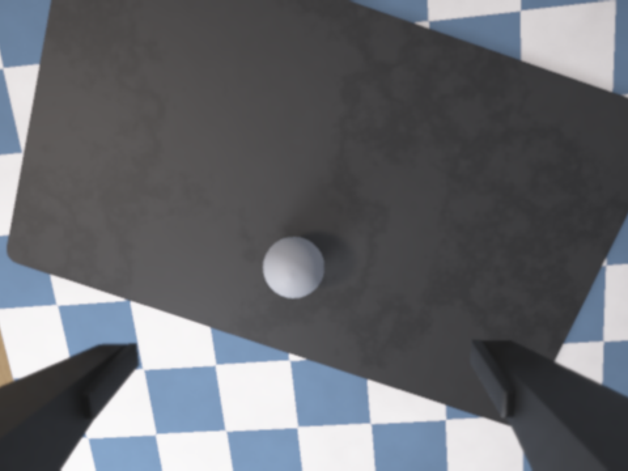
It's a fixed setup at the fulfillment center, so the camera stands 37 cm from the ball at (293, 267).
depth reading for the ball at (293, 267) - 37 cm
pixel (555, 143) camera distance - 38.2 cm
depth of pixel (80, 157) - 41 cm
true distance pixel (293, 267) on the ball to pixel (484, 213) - 16 cm
